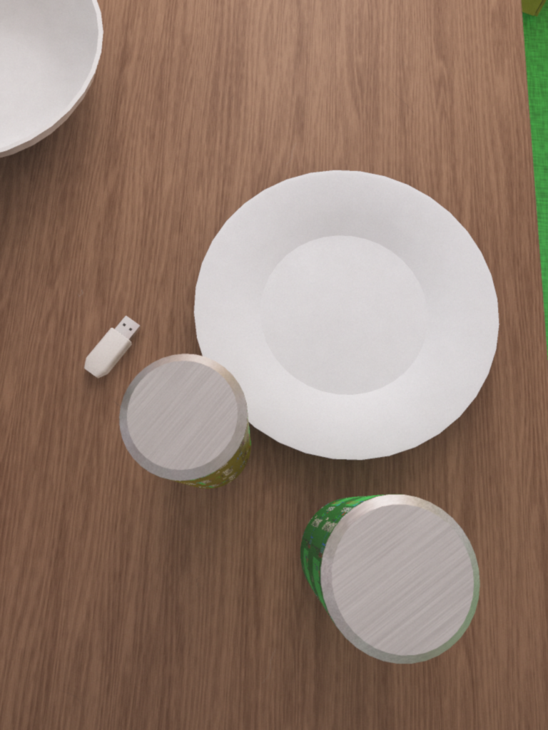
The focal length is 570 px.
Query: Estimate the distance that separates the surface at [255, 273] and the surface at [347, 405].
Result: Estimated: 108 mm.
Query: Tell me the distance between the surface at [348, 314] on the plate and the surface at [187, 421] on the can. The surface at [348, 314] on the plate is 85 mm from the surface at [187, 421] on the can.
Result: Straight line: 85 mm.
